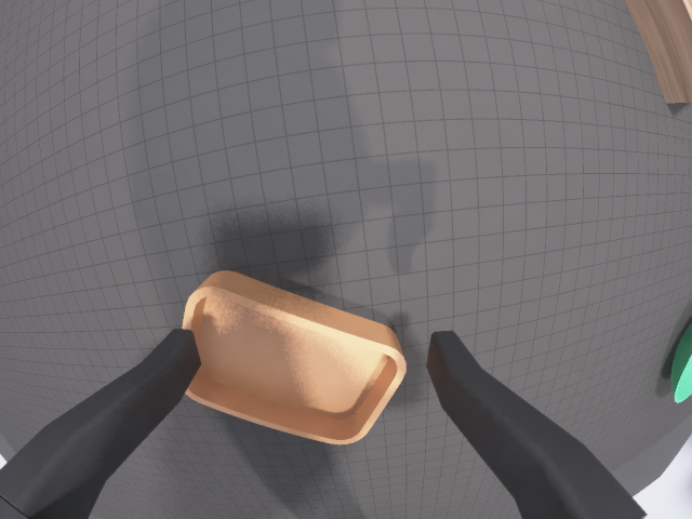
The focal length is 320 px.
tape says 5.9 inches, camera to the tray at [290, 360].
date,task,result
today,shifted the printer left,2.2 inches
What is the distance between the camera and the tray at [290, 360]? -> 5.9 inches.
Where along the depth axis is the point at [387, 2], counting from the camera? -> 4 inches.
